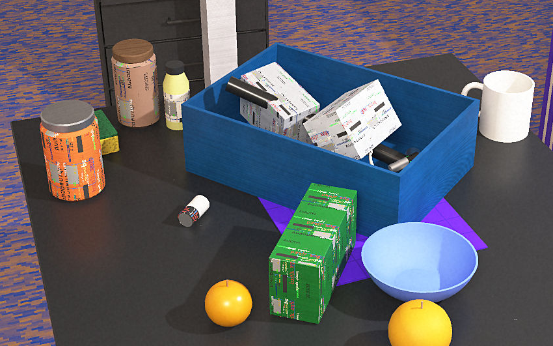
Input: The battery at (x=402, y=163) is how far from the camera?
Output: 1.58 m
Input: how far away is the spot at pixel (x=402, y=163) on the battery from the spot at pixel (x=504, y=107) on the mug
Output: 0.24 m
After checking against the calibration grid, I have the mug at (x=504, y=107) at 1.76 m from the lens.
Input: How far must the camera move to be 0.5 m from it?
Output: 1.26 m
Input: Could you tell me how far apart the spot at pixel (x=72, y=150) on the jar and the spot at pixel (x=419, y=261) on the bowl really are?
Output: 0.55 m
